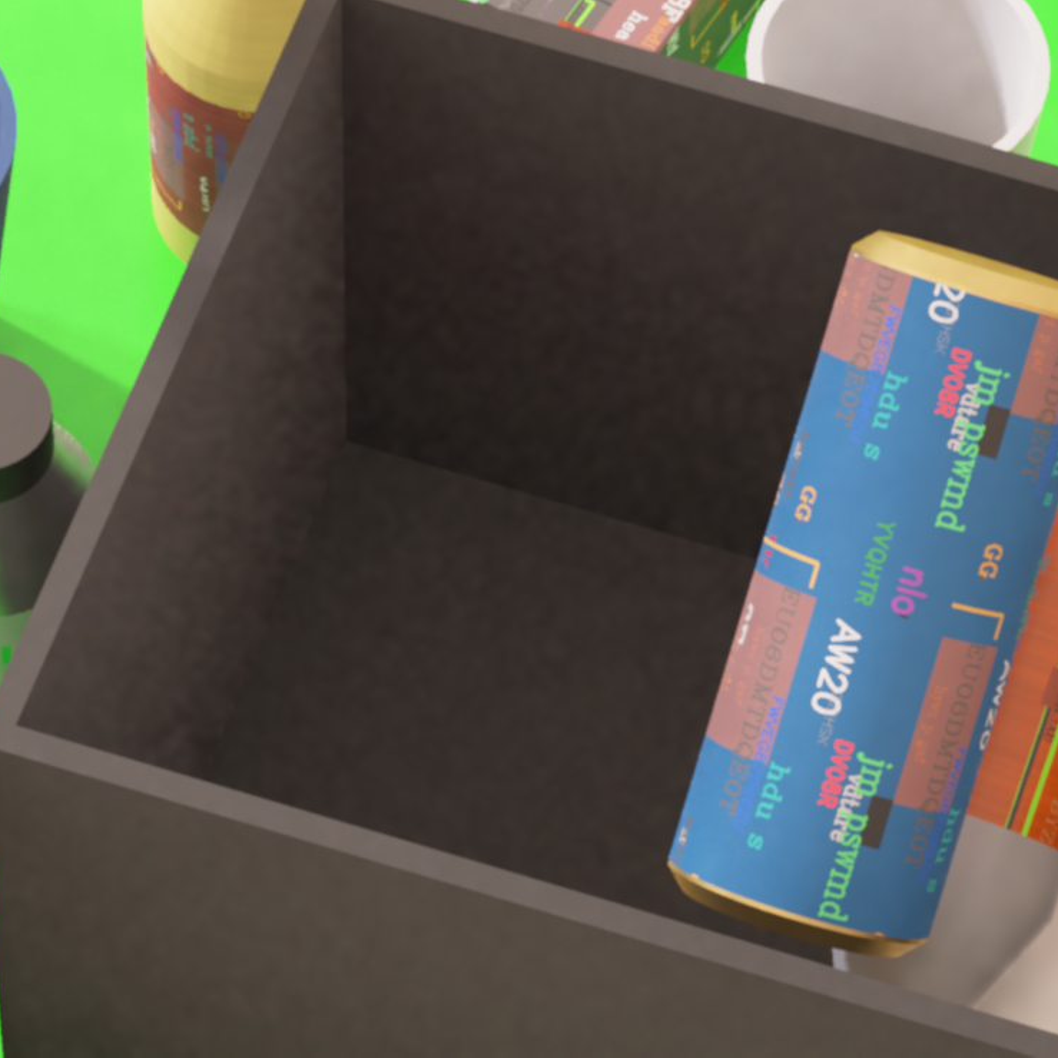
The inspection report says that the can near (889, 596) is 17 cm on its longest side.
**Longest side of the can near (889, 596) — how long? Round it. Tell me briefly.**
17 cm, as you mentioned.

